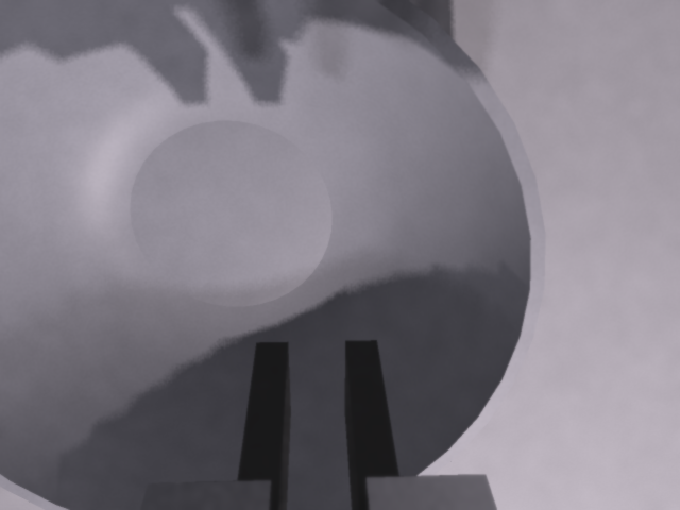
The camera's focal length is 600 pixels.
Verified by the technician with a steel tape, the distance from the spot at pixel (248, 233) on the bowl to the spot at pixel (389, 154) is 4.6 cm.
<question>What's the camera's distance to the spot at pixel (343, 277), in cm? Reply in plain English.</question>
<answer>Depth: 17.5 cm.</answer>
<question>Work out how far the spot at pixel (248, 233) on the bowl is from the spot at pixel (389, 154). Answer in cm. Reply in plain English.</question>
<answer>It comes to 4.6 cm.</answer>
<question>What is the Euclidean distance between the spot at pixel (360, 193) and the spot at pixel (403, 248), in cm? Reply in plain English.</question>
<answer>I get 1.9 cm.</answer>
